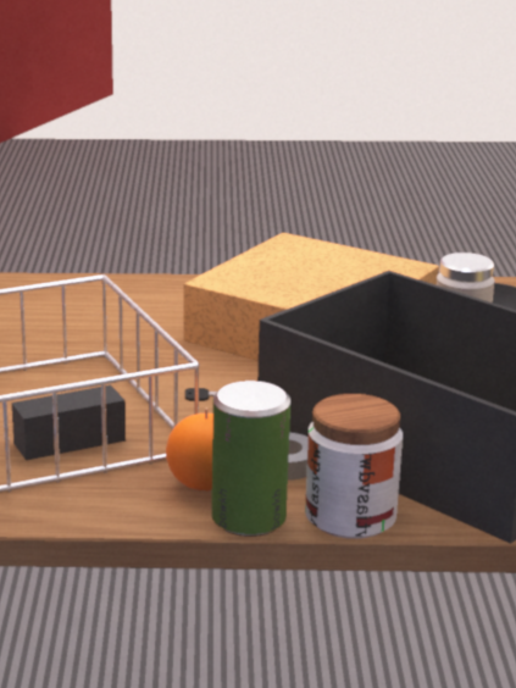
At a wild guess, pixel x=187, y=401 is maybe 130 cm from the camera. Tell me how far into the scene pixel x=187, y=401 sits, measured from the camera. 147.3 cm
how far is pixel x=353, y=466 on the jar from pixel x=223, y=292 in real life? 42.7 cm
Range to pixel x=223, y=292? 157.2 cm
